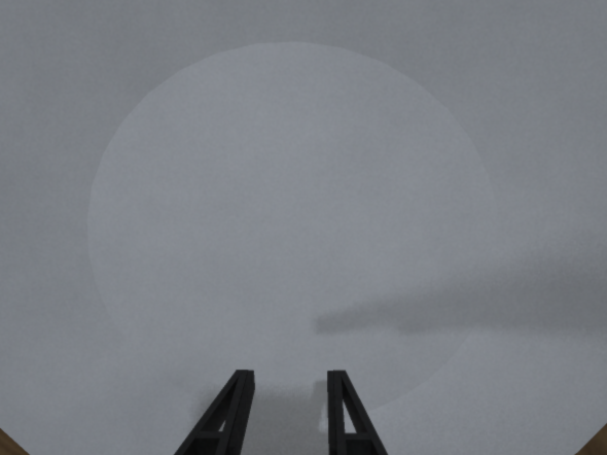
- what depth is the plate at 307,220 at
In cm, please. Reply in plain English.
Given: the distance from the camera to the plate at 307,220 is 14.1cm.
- It's 14.1cm.
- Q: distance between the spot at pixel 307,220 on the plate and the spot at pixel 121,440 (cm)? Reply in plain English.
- I get 11.3cm.
